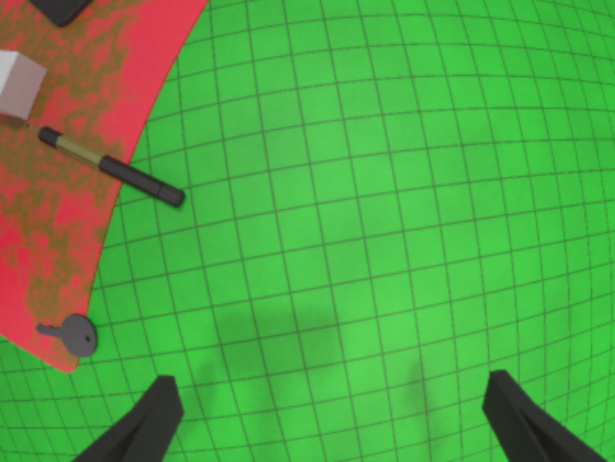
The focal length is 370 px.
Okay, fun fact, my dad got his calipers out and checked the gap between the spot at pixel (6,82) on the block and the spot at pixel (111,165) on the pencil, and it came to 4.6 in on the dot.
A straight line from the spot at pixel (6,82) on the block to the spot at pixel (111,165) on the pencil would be 4.6 in long.
